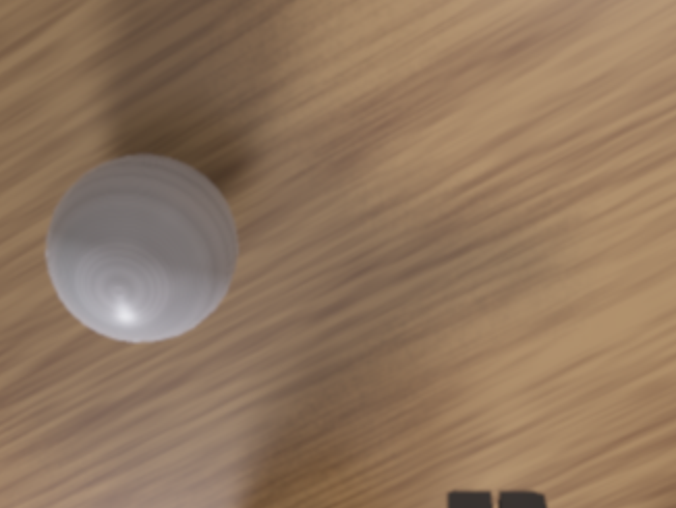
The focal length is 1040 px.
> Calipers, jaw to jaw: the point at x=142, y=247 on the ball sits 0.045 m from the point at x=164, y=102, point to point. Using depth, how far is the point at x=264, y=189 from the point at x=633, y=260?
0.094 m
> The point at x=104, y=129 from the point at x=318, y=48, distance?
0.056 m
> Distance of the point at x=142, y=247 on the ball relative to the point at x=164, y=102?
0.045 m
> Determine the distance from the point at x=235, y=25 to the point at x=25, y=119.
0.057 m
